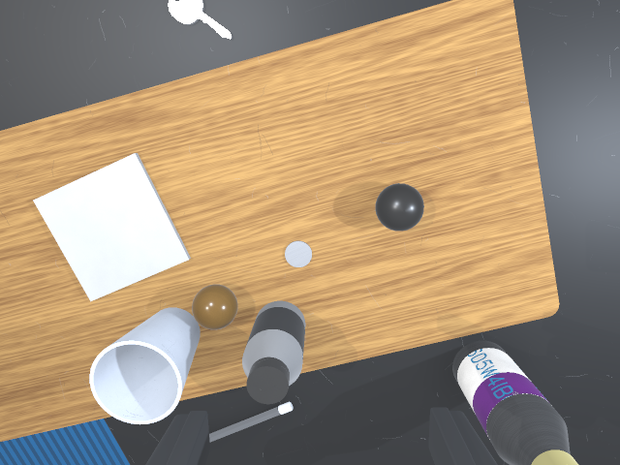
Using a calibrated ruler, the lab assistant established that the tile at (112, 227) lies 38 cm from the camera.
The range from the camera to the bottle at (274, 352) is 32 cm.
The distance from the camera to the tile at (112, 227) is 38 cm.
